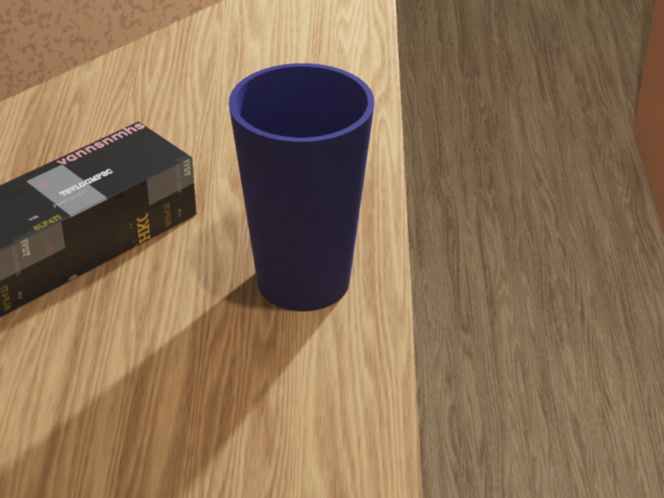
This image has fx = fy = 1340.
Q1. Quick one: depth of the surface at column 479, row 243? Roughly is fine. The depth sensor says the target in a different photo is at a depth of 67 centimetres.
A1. 219 centimetres.

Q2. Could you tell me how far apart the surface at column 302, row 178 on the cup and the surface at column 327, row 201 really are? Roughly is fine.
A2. 2 centimetres.

